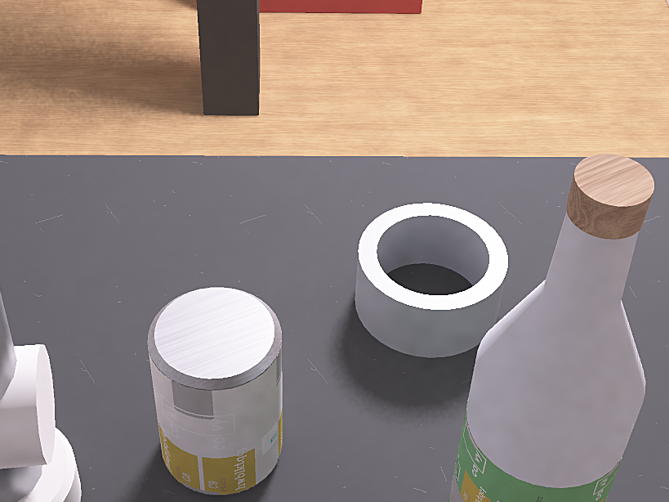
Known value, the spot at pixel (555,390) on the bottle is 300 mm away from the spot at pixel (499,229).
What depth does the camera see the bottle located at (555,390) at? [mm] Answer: 372 mm.
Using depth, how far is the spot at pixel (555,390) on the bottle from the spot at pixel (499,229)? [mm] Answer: 300 mm.
